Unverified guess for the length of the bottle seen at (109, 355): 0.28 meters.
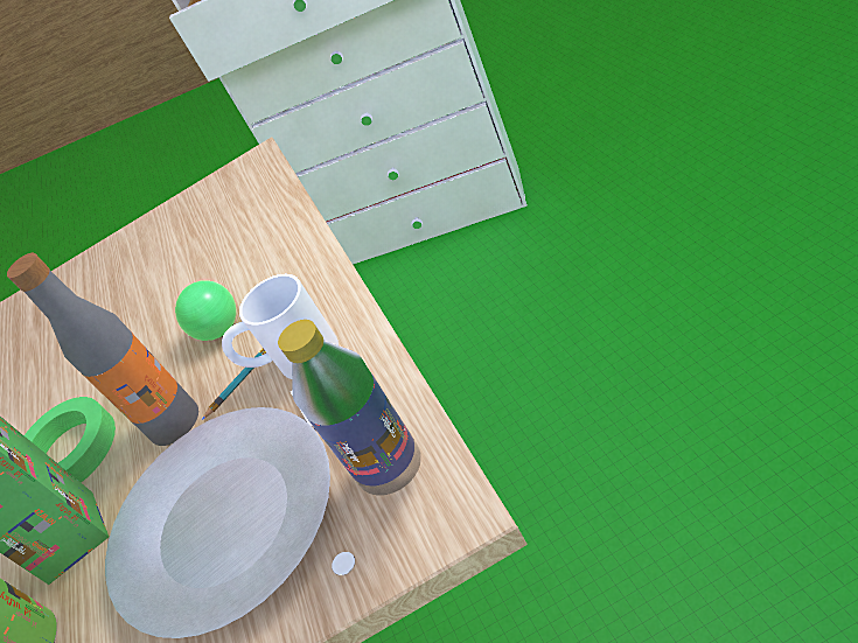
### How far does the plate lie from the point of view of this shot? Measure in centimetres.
69.1 cm

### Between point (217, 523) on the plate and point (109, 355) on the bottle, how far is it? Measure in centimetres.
18.2 cm

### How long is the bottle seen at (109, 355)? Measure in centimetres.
23.3 cm

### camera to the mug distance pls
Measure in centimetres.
78.4 cm

